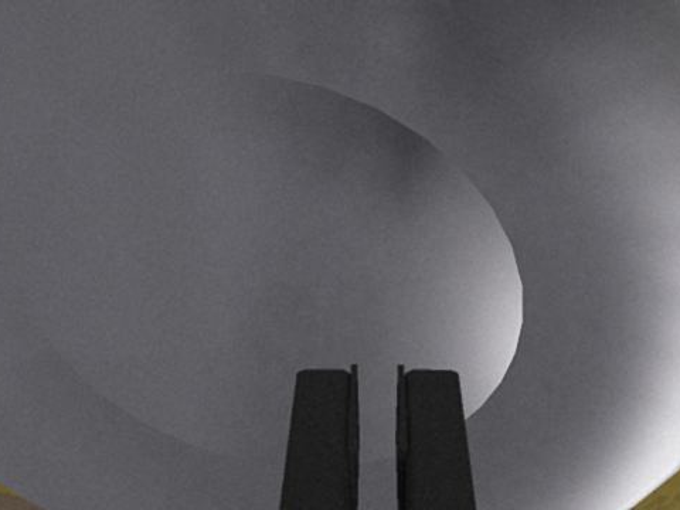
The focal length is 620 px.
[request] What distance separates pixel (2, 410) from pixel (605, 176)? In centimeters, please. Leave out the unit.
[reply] 19.8
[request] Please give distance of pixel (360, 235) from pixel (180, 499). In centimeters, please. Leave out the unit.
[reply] 13.6
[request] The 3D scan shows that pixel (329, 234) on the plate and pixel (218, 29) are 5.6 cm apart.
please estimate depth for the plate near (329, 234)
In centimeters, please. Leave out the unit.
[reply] 15.8
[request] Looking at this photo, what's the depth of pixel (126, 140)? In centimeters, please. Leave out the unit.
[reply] 15
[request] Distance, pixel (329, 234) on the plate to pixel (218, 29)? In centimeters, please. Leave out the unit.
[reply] 5.6
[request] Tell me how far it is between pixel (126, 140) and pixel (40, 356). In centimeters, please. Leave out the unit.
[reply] 9
